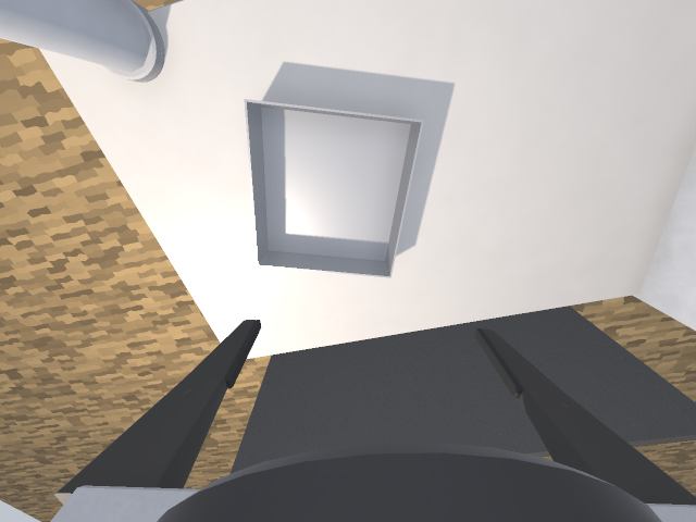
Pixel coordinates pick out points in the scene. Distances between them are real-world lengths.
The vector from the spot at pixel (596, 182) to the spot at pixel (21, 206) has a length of 2236 millimeters.
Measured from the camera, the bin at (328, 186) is 413 millimeters away.
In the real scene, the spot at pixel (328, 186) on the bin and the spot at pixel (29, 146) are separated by 1634 millimeters, point to point.
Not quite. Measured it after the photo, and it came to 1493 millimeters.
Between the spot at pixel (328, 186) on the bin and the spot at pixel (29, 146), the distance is 1493 millimeters.
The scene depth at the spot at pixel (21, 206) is 1140 millimeters.
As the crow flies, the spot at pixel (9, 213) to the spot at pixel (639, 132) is 2157 millimeters.
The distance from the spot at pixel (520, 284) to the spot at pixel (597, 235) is 140 millimeters.
